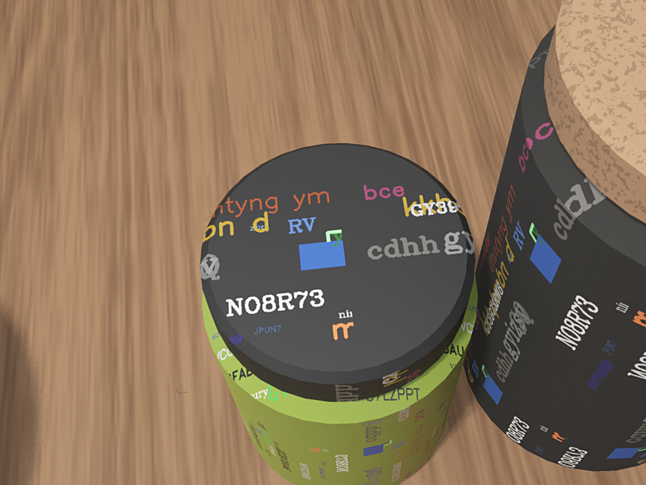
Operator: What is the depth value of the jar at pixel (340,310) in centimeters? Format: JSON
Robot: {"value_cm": 17}
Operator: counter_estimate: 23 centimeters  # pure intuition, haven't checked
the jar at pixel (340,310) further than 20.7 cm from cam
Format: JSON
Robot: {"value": false}
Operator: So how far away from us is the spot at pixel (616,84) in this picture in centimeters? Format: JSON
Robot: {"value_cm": 13.8}
